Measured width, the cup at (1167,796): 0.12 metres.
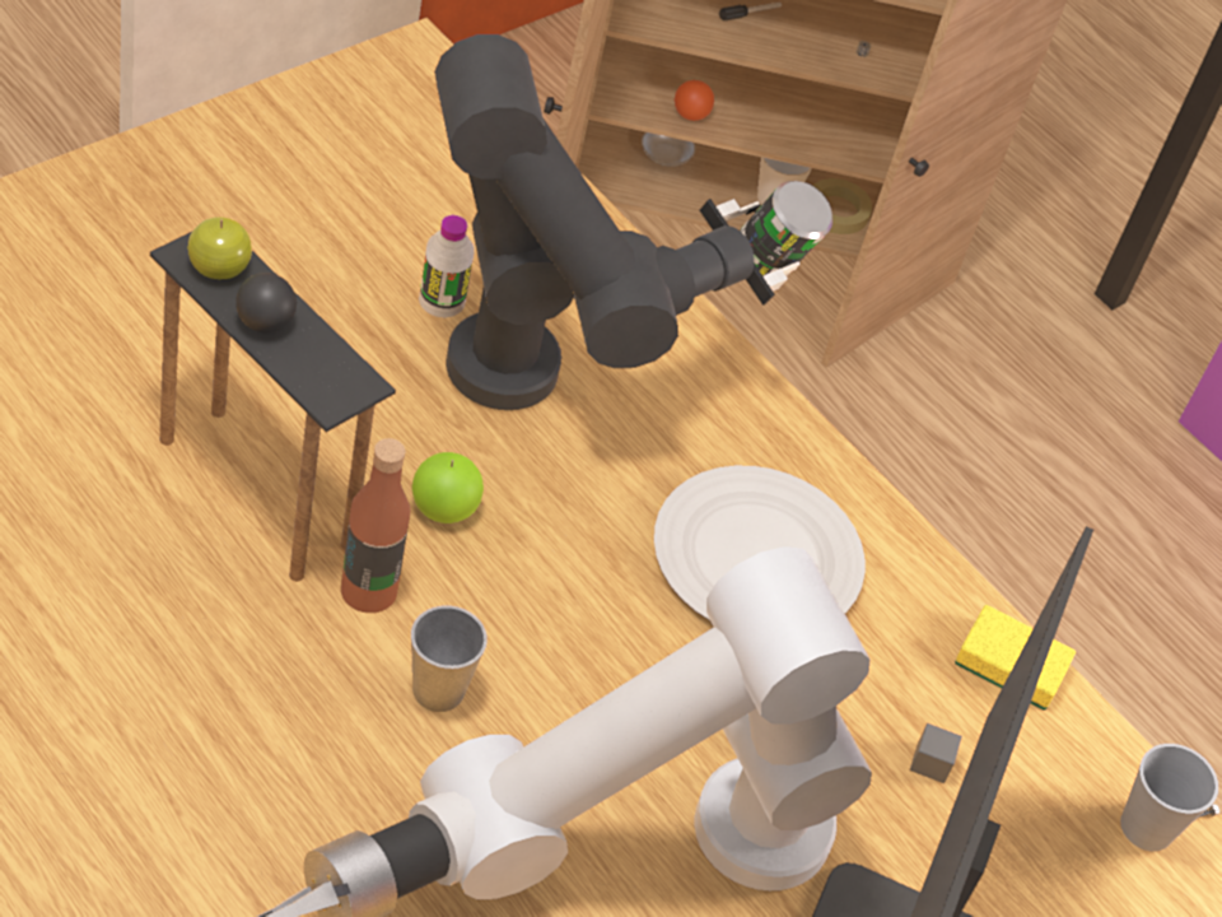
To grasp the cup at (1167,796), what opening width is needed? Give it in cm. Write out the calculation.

True size ≈ 12.0 cm (from the question)
Answer: 12.0 cm
